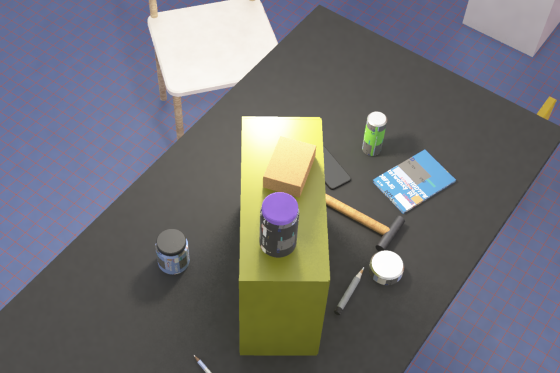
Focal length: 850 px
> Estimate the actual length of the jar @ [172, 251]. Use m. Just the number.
0.11
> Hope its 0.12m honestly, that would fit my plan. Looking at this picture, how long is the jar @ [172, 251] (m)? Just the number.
0.11
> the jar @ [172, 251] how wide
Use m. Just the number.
0.08
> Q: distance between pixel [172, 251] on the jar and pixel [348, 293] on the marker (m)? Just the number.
0.44
